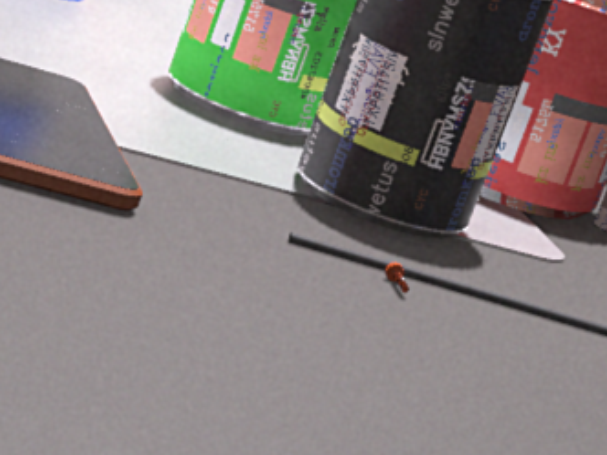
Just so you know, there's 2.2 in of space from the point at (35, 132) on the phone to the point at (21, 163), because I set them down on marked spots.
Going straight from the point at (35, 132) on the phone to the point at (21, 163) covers 2.2 in.
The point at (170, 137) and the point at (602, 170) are 10.1 in apart.
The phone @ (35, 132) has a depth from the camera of 48.7 in.
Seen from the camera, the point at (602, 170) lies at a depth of 58.3 in.
